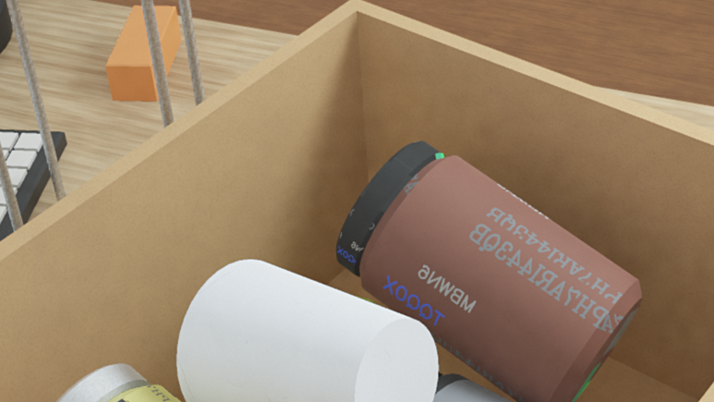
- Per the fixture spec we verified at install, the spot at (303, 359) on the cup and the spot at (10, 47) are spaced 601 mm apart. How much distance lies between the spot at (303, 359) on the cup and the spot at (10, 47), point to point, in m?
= 0.601
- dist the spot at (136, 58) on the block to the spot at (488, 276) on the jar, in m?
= 0.426
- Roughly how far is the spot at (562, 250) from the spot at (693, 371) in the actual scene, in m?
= 0.139
